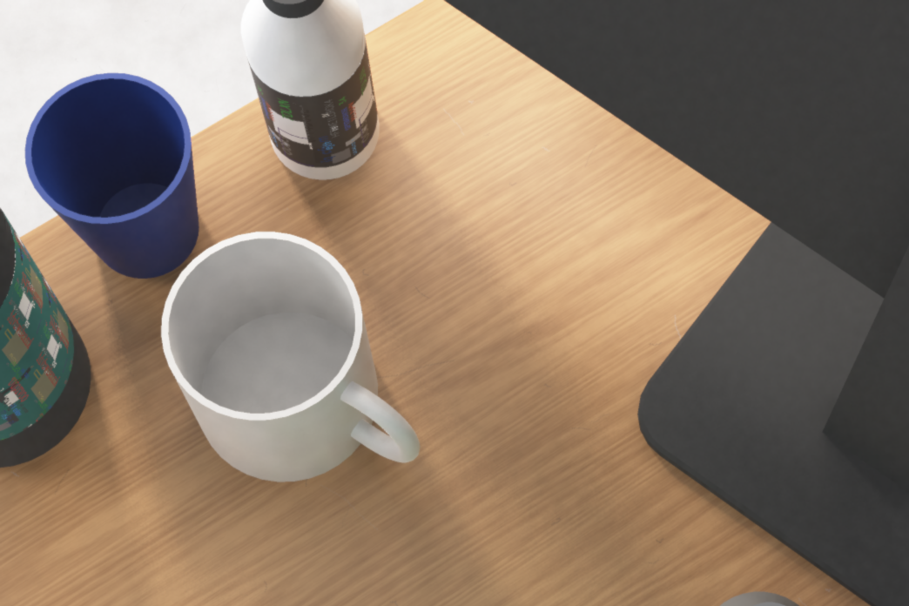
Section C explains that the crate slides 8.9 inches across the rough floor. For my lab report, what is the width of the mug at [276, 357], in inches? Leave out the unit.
3.3
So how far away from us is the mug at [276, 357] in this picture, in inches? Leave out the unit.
39.2
